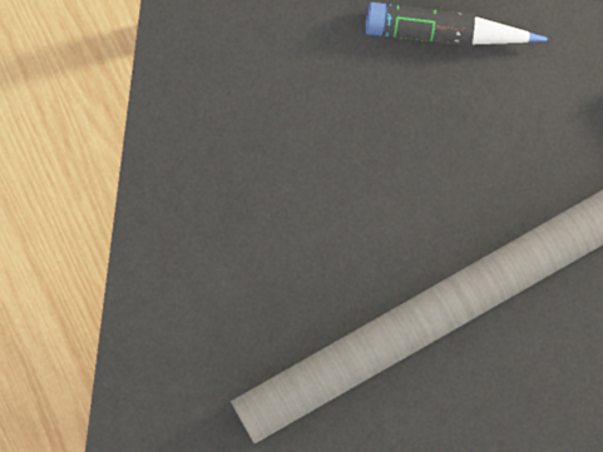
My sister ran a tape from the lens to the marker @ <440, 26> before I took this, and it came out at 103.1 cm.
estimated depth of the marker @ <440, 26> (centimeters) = 103.1
